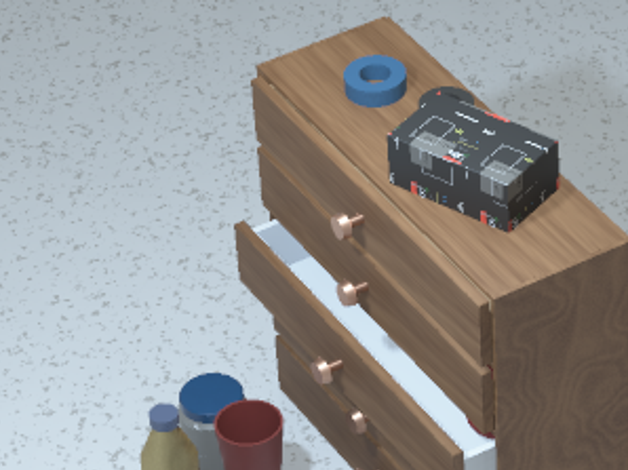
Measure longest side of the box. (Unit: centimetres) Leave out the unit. 16
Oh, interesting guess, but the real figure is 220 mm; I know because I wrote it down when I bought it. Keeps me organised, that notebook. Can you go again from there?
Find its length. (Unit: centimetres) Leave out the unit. 22
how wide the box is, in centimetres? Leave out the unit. 13
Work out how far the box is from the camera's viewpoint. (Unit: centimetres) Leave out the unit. 407
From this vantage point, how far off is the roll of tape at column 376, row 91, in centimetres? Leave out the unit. 428
